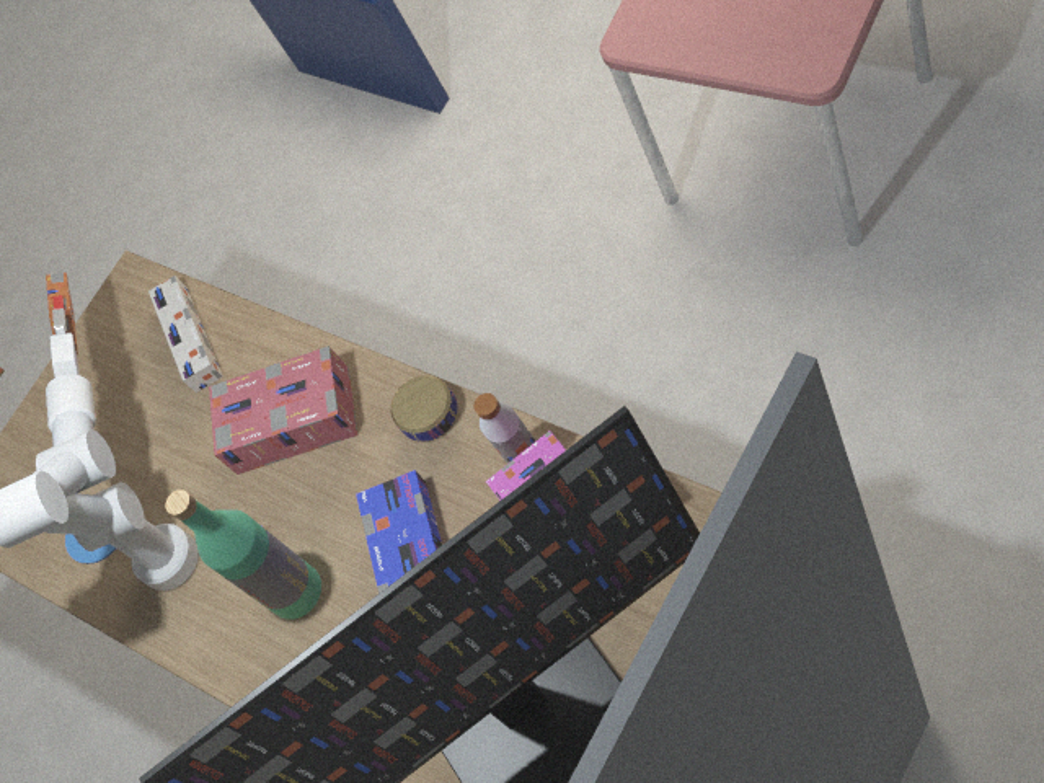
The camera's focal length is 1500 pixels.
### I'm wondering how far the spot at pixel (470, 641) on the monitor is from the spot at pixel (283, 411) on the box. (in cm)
Approximately 58 centimeters

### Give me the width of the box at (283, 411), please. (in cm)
Approximately 12 centimeters

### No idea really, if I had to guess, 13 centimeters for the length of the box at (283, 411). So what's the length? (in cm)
Approximately 19 centimeters

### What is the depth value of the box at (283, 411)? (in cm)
Approximately 199 centimeters

